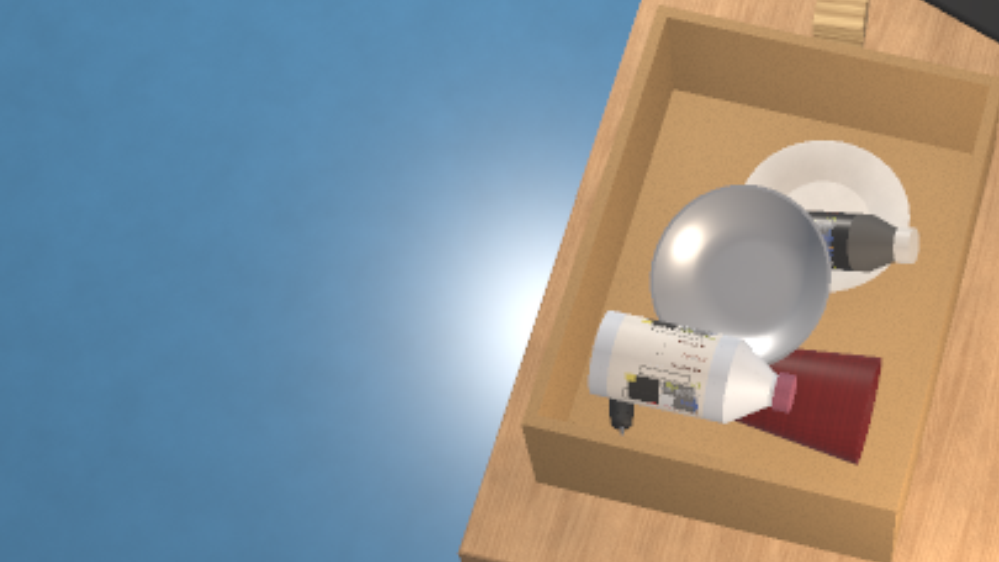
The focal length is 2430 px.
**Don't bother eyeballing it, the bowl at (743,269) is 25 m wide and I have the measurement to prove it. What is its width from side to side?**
25 m can't be right. It looks like about 0.15 m.

